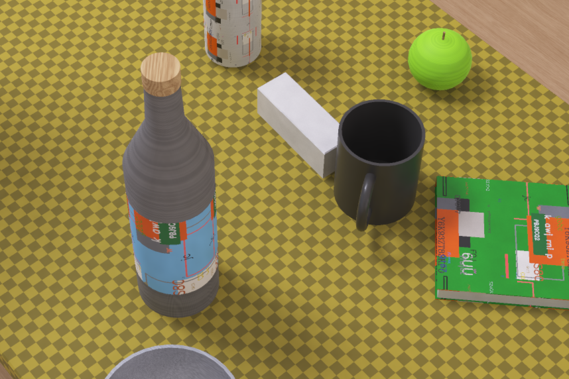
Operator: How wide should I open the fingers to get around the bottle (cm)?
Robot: ~7.3 centimeters
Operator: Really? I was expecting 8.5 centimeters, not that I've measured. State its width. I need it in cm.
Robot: ~7.3 centimeters
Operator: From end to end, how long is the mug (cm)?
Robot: ~12 centimeters
